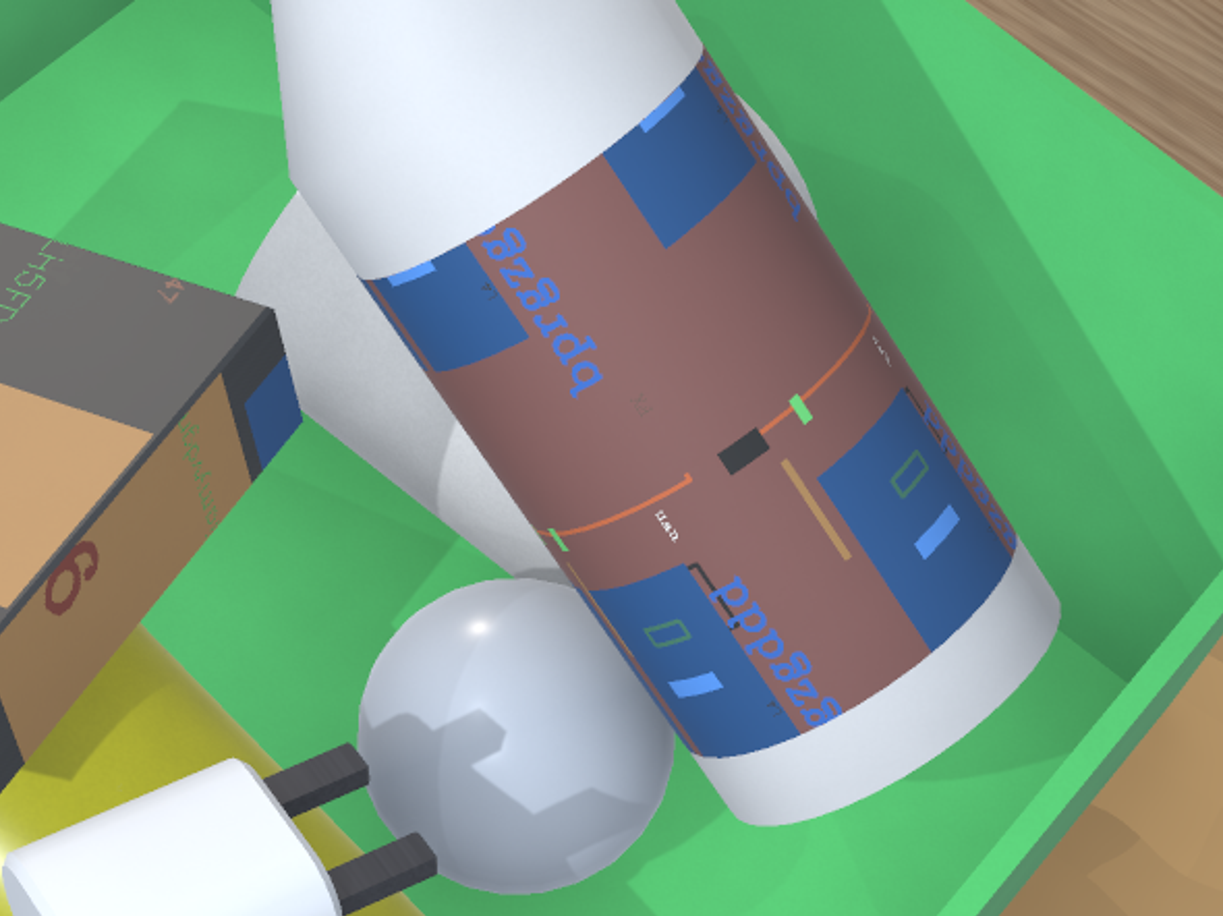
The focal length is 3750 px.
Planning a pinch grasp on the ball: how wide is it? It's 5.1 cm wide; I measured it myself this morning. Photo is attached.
5.1 cm

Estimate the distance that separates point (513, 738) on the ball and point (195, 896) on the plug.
10 cm

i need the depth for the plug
55.6 cm

